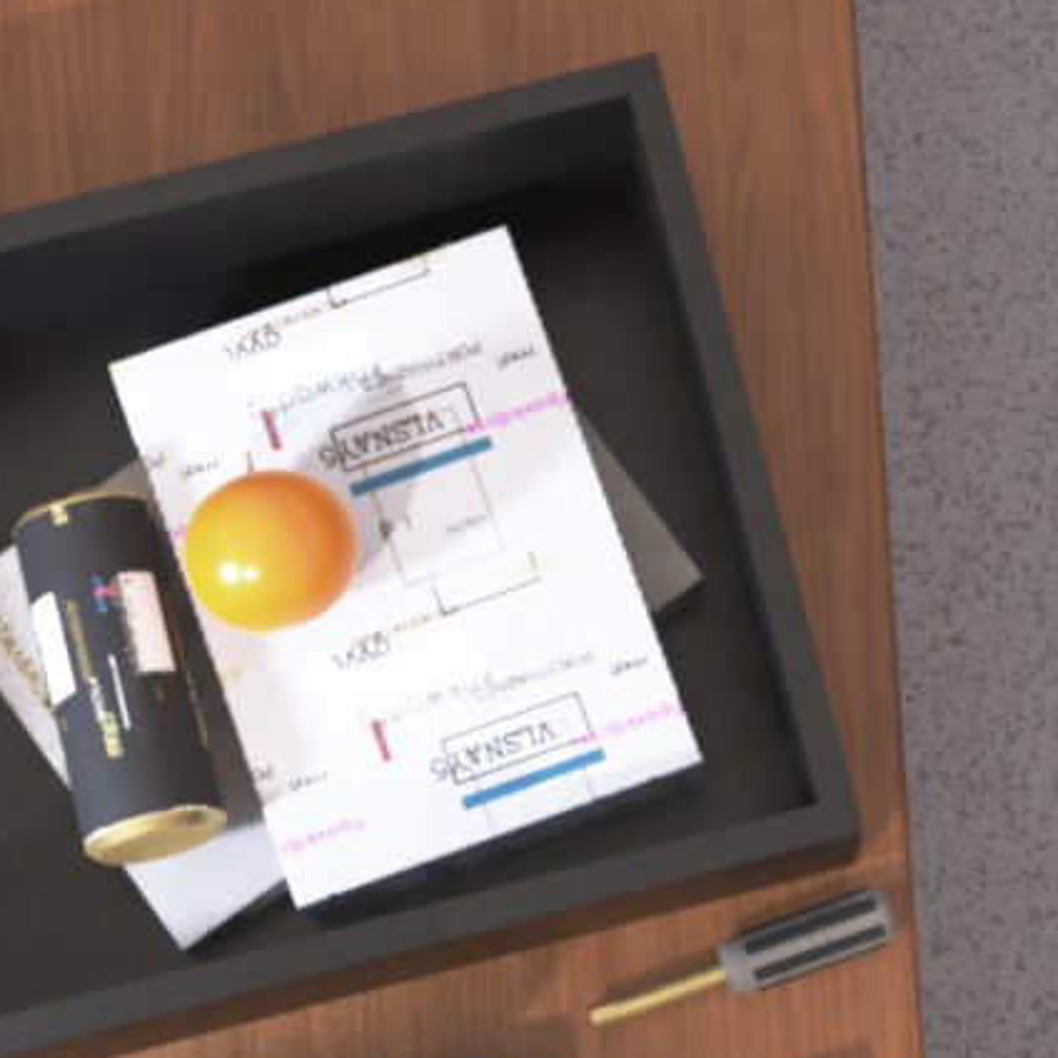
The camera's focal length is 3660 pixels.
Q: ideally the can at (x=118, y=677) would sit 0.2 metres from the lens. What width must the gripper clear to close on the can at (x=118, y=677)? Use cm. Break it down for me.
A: Depth ≈ 135.1 cm
Edges: (52, 691), (188, 658)
Size in pixels = √((188 − 52)² + (691 − 658)²) = 140 px
Physical size = depth × size in pixels ÷ focal length = 135.1 × 140 ÷ 3660 = 5.2 cm
